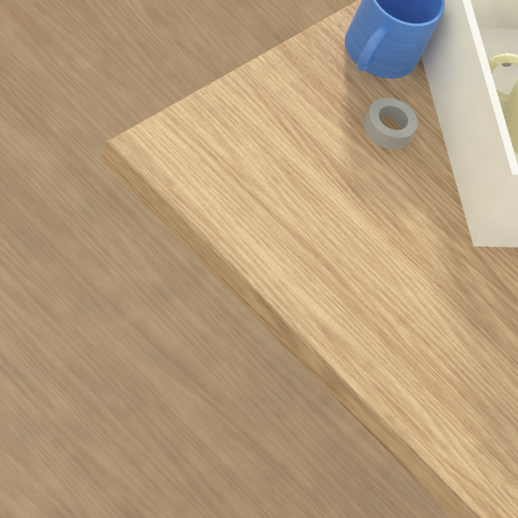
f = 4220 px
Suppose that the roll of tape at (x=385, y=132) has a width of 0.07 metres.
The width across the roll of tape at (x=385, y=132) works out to 0.07 metres.
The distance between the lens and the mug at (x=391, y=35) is 5.92 metres.
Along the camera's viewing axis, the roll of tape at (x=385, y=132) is 5.89 metres out.
